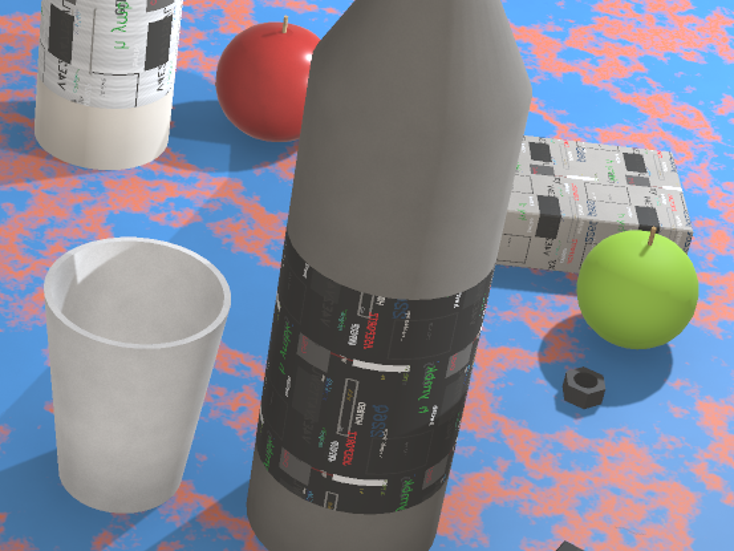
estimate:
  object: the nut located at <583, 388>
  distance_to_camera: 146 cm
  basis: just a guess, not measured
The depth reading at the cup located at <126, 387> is 85 cm.
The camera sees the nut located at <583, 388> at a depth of 101 cm.
